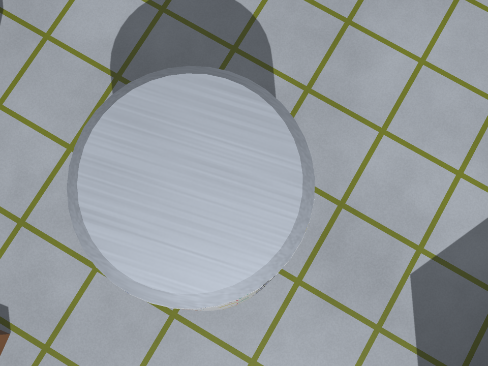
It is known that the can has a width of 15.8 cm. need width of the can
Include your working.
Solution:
Real span ≈ 15.8 cm, as given
There's nothing to calculate: the width is 15.8 cm.
